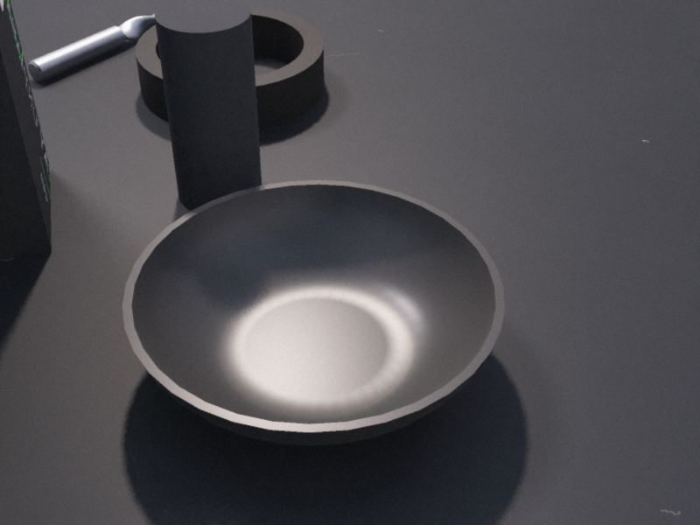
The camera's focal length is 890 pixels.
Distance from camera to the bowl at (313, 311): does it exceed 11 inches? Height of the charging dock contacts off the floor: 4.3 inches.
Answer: Yes
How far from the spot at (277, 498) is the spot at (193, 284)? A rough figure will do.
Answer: ~4 inches
